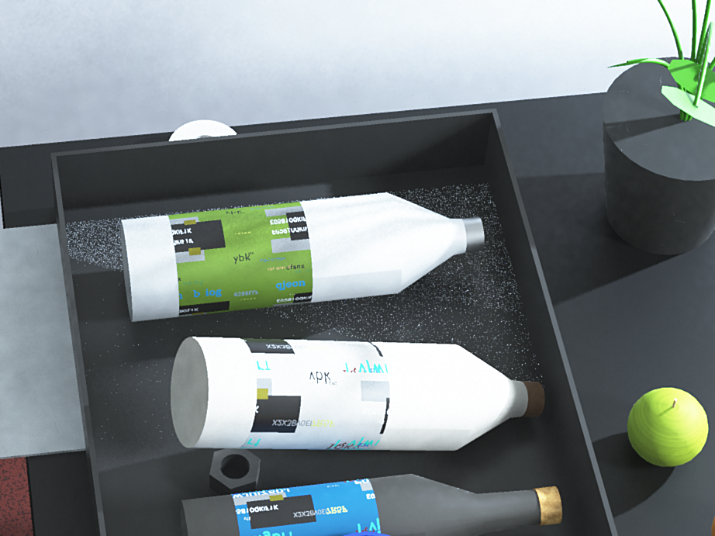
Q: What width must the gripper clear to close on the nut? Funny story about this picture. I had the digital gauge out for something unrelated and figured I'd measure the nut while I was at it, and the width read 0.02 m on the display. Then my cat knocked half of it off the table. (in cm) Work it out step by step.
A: Real span = 2.0 cm (as stated)
There's nothing to calculate: the width is 2.0 cm.
